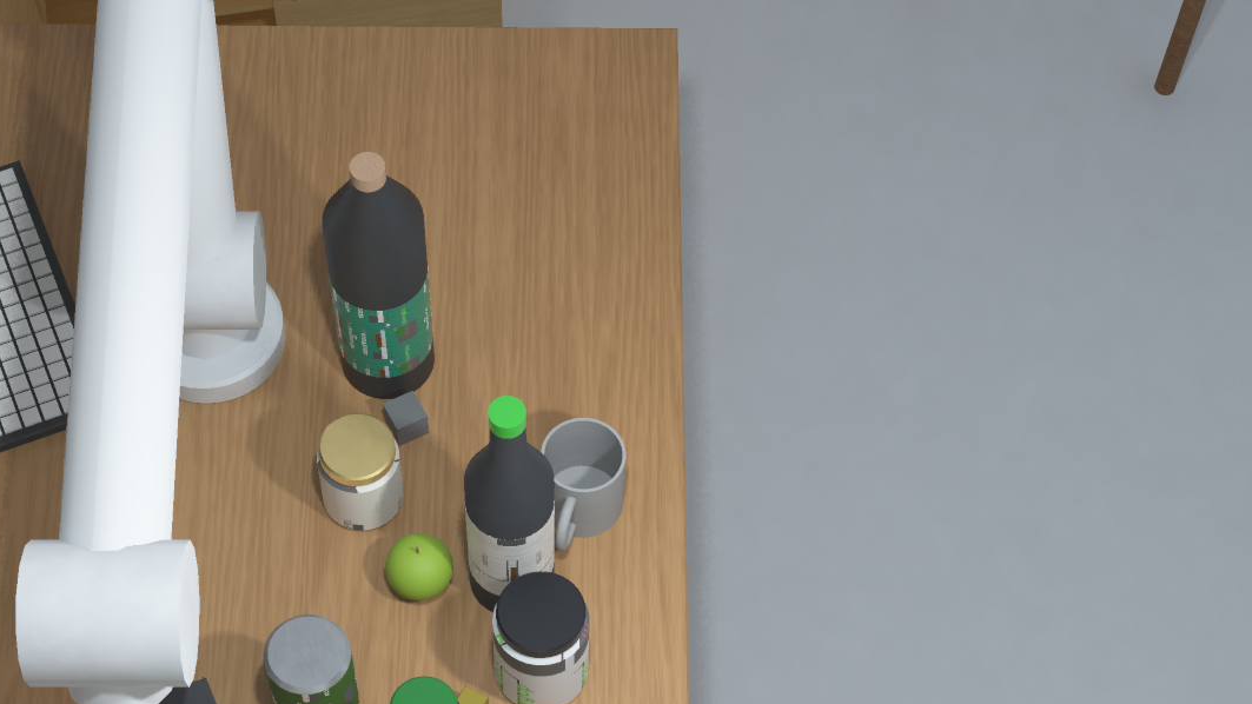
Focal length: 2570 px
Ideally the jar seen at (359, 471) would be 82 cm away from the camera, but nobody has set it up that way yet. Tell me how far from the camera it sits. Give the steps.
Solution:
True size ≈ 7.2 cm
Edges: (319, 477), (399, 466)
Size in the image = √((399 − 319)² + (477 − 466)²) = 81 px
Distance = focal length × true size / size in the image = 2570 × 7.2 / 81 = 228.4 cm
